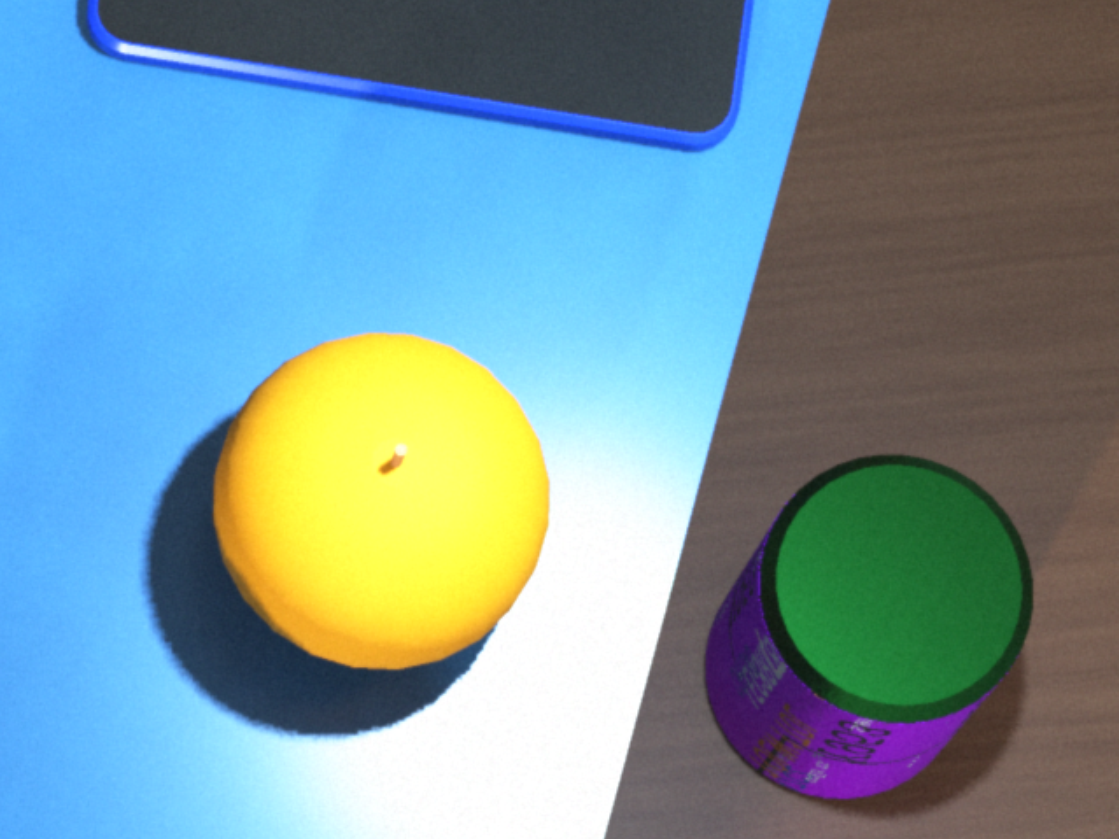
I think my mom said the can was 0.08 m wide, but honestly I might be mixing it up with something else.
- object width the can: 0.07 m
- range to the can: 1.7 m
